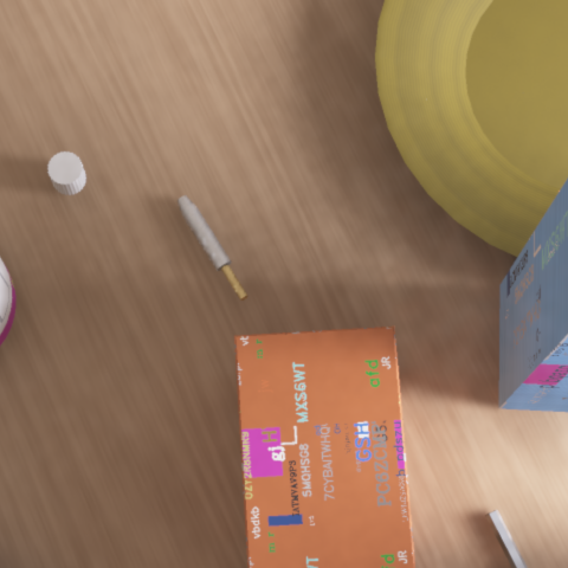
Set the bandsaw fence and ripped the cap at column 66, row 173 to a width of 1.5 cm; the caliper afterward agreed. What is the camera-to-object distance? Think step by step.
Real span ≈ 1.5 cm (given)
Endpoints: (51, 178), (83, 168)
Span in the image = √((83 − 51)² + (178 − 168)²) = 34 px
Focal length ≈ 1480 px
Distance from the camera = focal length × real span ÷ span in the image = 1480 × 1.5 ÷ 34 = 65.3 cm
